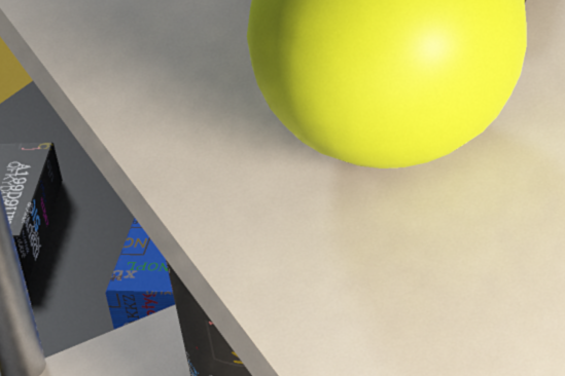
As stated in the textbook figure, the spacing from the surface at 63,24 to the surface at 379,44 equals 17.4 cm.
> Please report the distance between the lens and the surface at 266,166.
The depth is 74.7 cm.
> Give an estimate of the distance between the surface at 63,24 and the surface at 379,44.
You said it's 17.4 cm.
